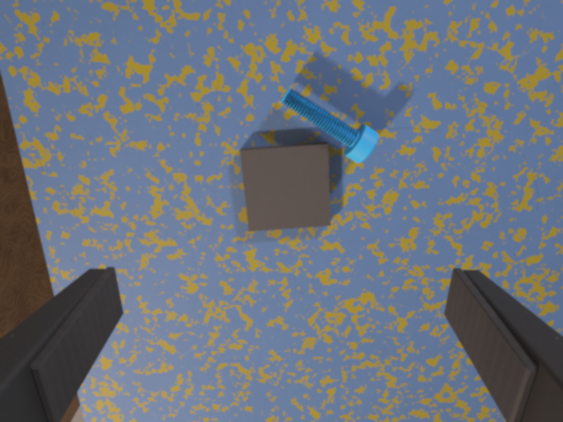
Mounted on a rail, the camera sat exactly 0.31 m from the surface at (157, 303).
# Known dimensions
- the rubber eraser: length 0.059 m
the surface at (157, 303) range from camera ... 0.31 m.
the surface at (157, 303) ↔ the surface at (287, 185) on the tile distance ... 0.14 m.
